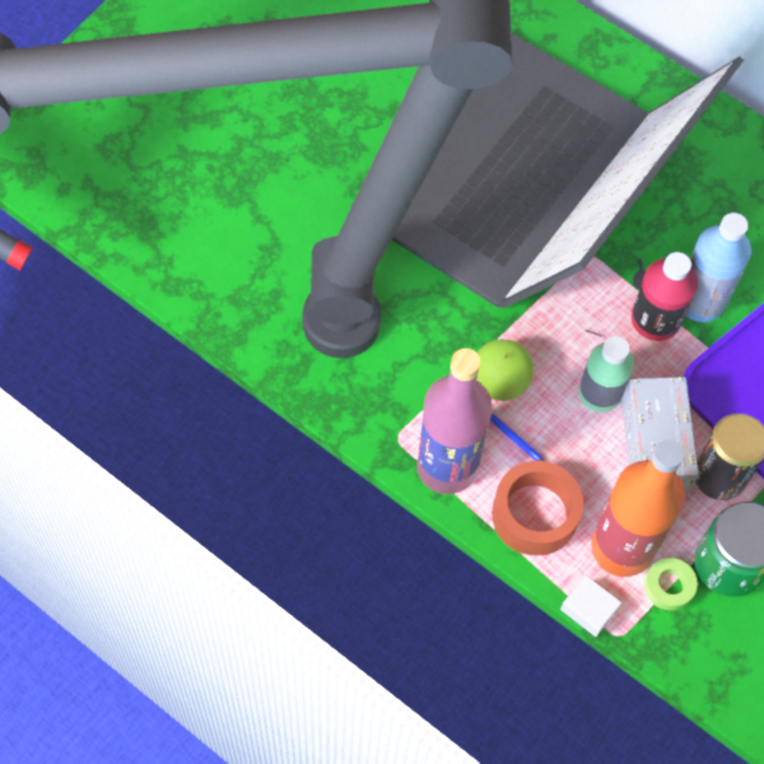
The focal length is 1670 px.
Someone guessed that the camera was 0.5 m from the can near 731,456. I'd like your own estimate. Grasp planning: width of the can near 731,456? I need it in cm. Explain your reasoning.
Depth ~ 193.5 cm
Edges: (707, 443), (755, 471)
Size in pixels = sqrt((755 - 707)**2 + (471 - 443)**2) = 56 px
True size = depth * size in pixels / focal length = 193.5 * 56 / 1670 = 6.5 cm
